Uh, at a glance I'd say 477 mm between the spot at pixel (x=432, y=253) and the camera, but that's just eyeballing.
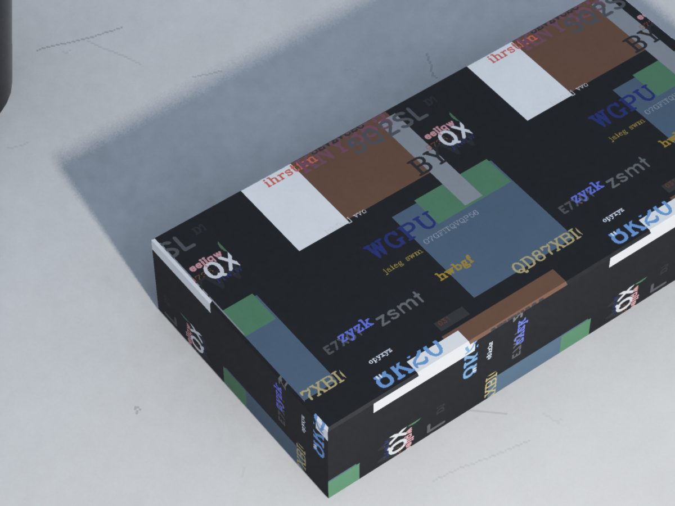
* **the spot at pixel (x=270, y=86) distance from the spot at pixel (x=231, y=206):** 92 mm
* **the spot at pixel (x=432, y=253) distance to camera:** 642 mm
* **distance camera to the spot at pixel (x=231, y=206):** 654 mm
